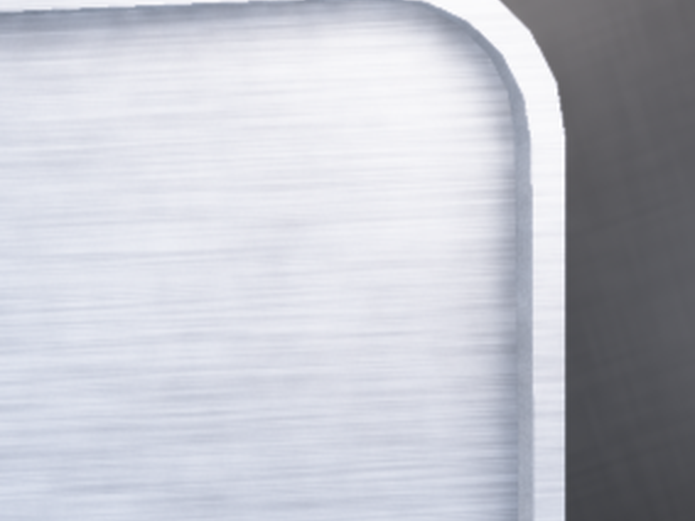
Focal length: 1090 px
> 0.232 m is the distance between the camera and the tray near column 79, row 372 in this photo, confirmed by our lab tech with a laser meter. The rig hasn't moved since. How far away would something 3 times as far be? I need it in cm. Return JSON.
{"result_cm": 69.6}
